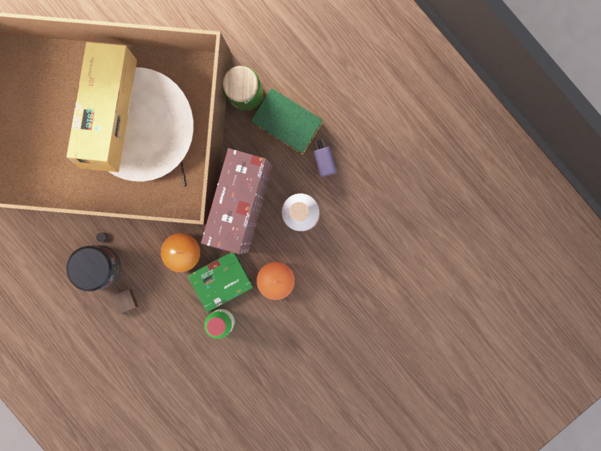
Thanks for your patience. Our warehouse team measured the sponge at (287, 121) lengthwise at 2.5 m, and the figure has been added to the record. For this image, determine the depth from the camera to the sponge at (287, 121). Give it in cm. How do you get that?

2.5 m can't be right, so I'll go by the picture.
Real size ≈ 10.4 cm
Edge pixels: (261, 105), (313, 137)
Apparent size = √((313 − 261)² + (137 − 105)²) = 61 px
Focal length ≈ 1360 px
Distance = focal length × real size / apparent size = 1360 × 10.4 / 61 = 231.9 cm
